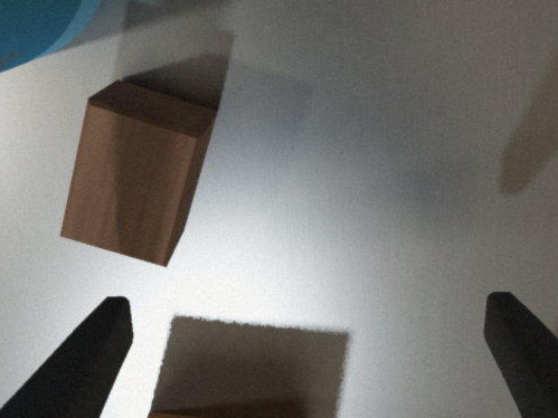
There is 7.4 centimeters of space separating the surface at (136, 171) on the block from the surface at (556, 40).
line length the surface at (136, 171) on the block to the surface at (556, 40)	7.4 centimeters
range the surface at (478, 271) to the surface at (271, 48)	5.8 centimeters
